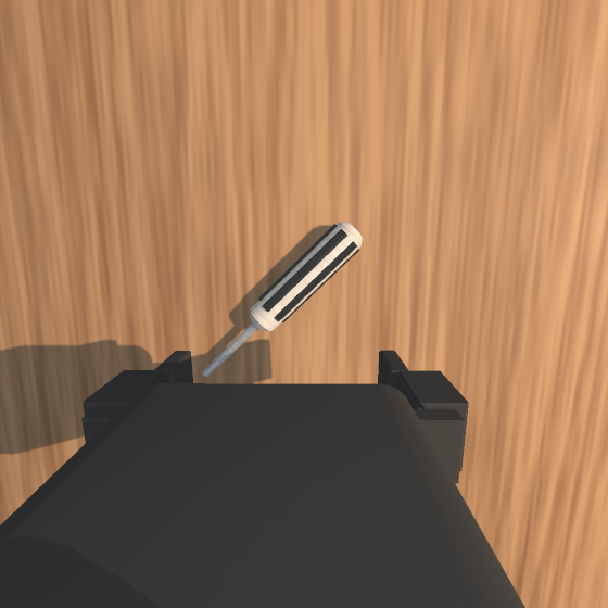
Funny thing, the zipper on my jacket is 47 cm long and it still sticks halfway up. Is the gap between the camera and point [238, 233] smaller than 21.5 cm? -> Yes
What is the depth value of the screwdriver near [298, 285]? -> Roughly 16.9 cm.
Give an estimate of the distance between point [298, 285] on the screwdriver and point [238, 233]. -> approx 4.3 cm
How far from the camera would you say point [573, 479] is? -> 20.2 cm, roughly.
